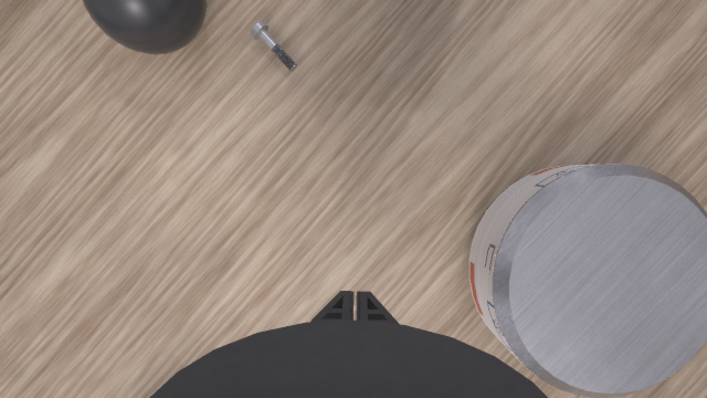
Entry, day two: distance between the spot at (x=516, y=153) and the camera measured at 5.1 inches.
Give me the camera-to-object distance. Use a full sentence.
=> Relative to the camera, the spot at (x=516, y=153) sits at a depth of 5.1 inches.
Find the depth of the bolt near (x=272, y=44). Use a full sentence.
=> The range from the camera to the bolt near (x=272, y=44) is 4.7 inches.
